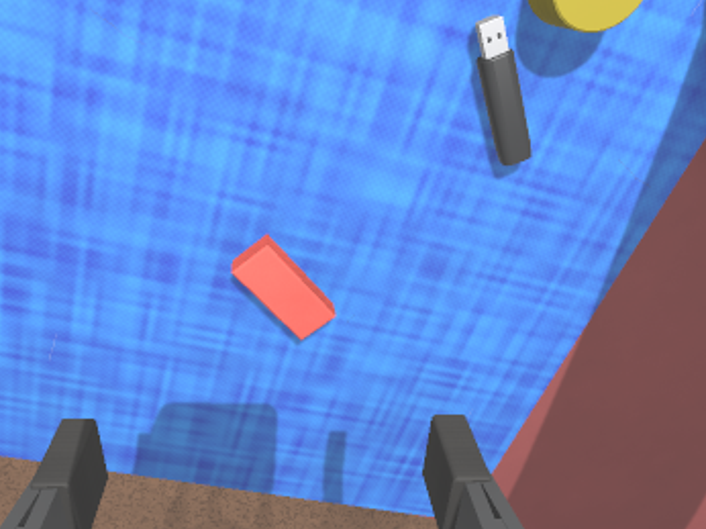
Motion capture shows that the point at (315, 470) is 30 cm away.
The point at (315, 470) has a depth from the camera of 30 cm.
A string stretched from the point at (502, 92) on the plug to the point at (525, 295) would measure 9.8 cm.
